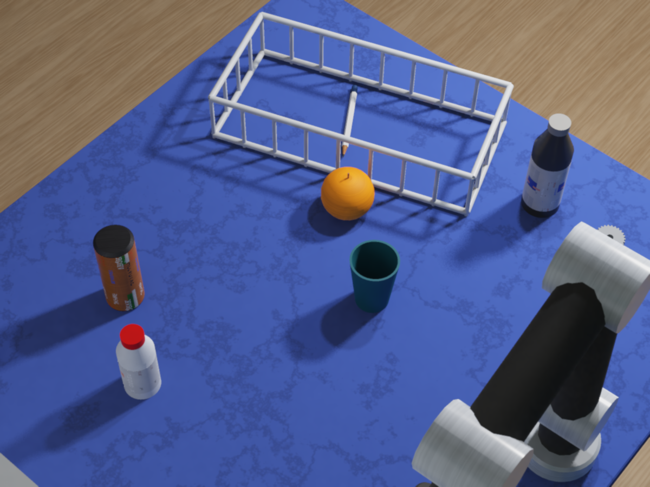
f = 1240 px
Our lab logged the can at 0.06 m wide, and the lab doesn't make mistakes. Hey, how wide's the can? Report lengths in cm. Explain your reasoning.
Real span ≈ 6.0 cm (as stated)
Answer: 6.0 cm
